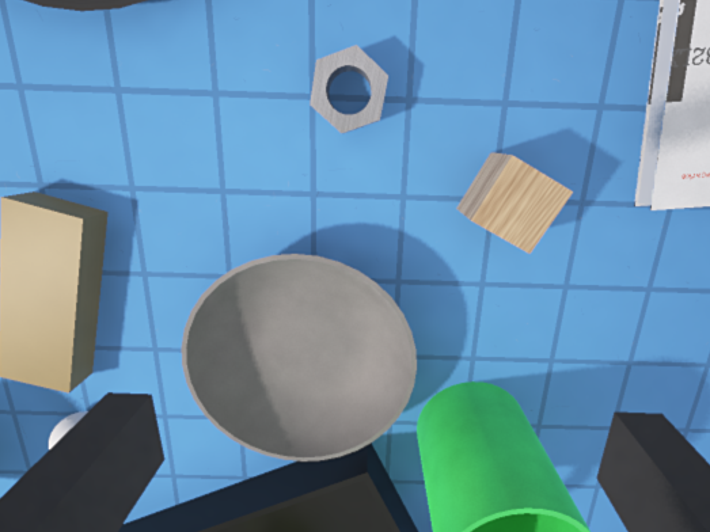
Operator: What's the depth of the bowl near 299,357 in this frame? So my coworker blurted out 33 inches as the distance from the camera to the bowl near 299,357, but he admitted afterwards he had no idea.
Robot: 11 inches.
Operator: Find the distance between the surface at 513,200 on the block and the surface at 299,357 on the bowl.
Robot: 7 inches.
